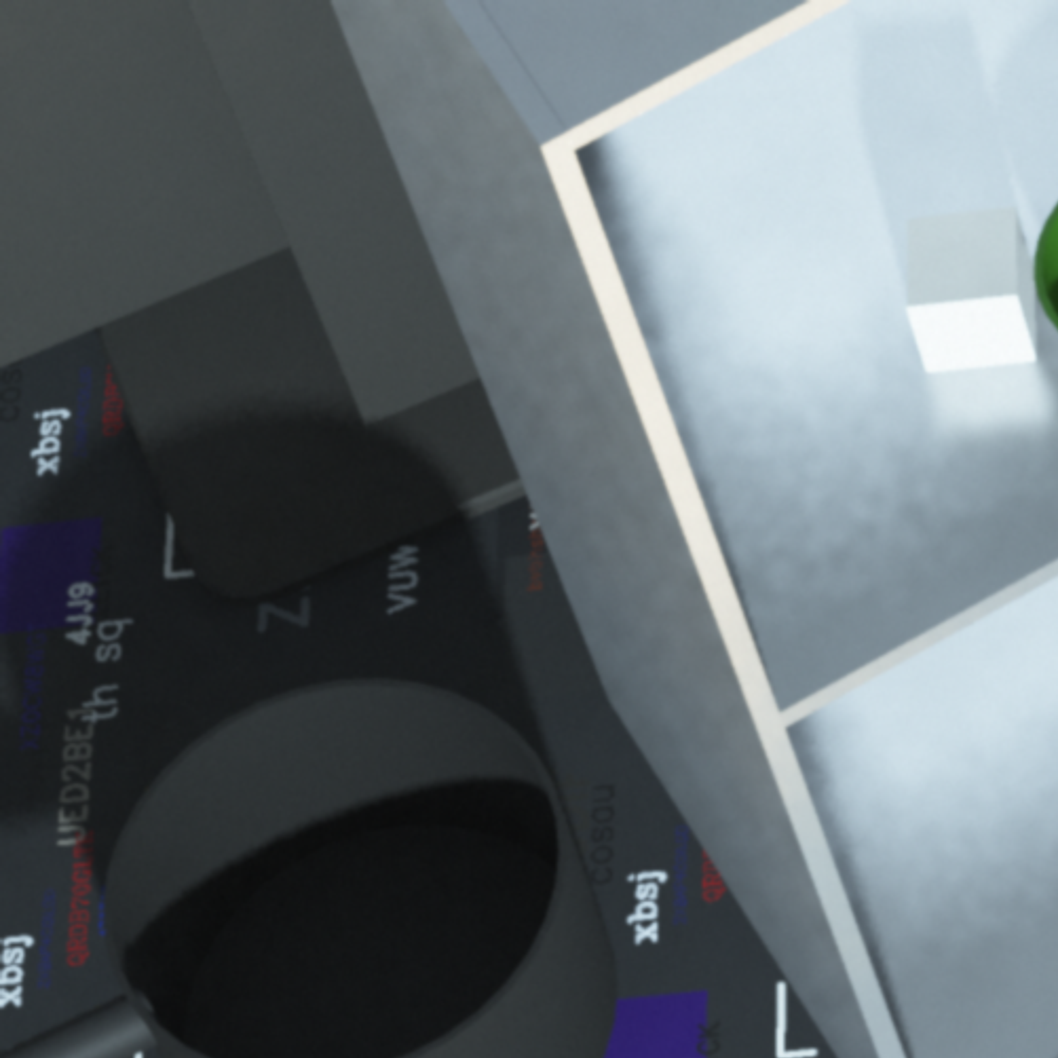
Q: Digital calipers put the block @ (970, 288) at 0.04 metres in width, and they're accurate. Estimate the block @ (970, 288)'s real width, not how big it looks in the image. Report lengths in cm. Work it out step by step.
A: Actual size ~ 4.0 cm (given)
Answer: 4.0 cm
